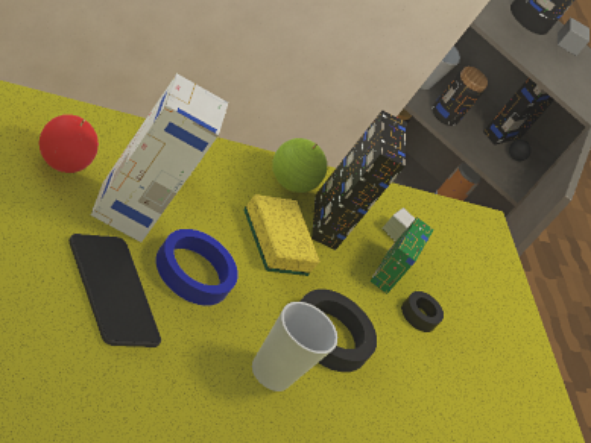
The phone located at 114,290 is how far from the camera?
2.14 metres
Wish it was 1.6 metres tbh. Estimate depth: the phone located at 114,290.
2.14 metres
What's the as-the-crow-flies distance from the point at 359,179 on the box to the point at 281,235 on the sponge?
0.12 metres
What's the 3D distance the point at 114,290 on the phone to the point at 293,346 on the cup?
0.22 metres
